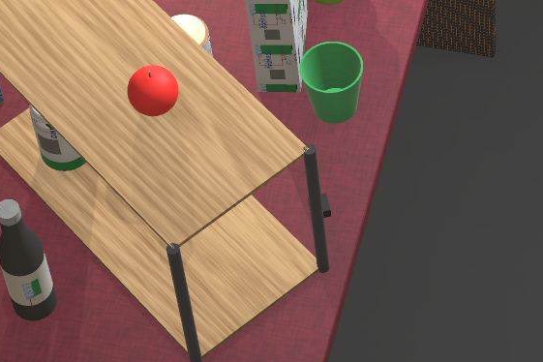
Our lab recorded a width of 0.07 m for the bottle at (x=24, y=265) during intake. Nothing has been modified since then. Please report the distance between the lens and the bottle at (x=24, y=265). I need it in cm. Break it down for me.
Actual size = 7.0 cm, as given
Edges: (1, 265), (44, 253)
Size in pixels = sqrt((44 - 1)**2 + (265 - 253)**2) = 45 px
Focal length ~ 2530 px
Depth = focal length * actual size / size in pixels = 2530 * 7.0 / 45 = 393.6 cm
